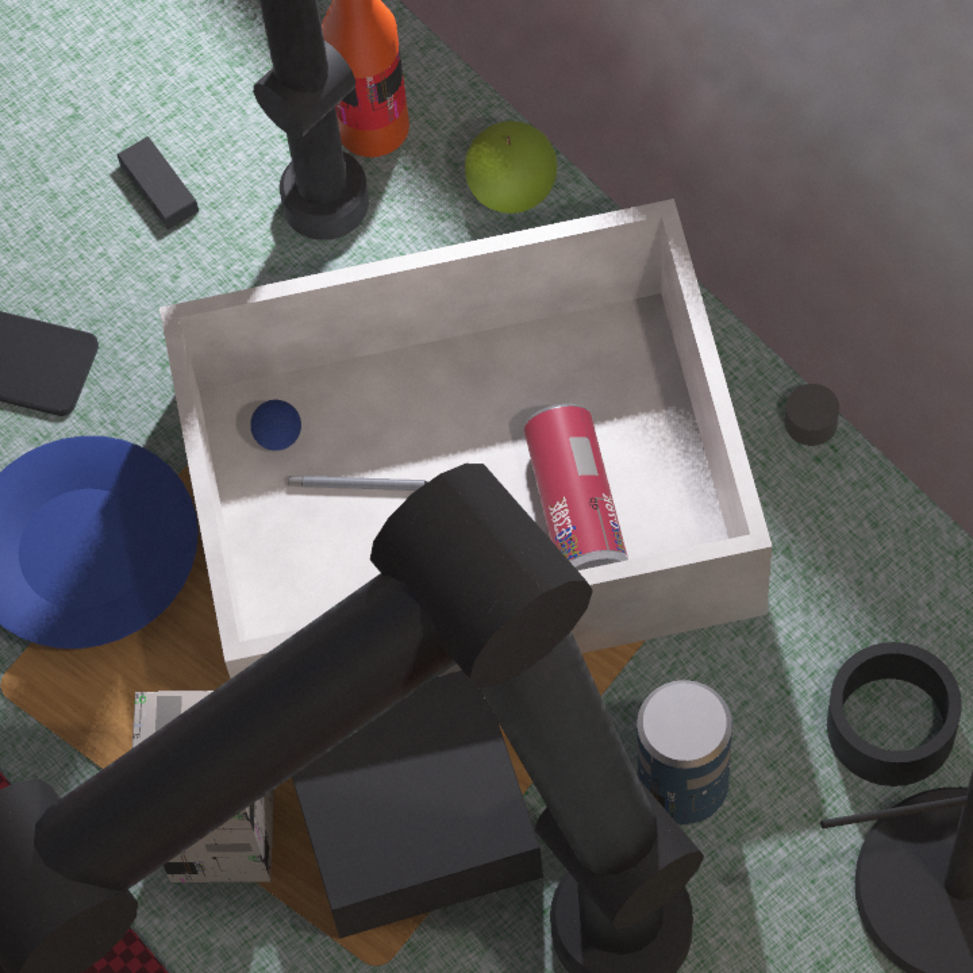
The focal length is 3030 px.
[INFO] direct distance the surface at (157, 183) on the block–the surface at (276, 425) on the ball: 0.3 metres
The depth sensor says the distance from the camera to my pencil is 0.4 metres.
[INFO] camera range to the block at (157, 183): 2.5 metres
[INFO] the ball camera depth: 2.3 metres
